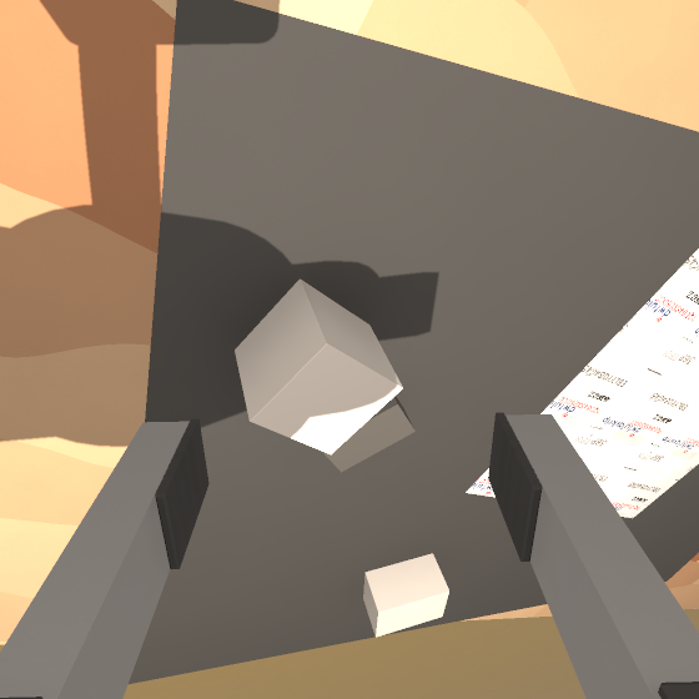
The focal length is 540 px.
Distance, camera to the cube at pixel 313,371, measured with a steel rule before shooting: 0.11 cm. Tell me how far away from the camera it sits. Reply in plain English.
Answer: I think there's been a mix-up: it looks like 19.5 cm, not 0.11 cm.
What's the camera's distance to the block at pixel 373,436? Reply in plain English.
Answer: Maybe 27.1 cm.
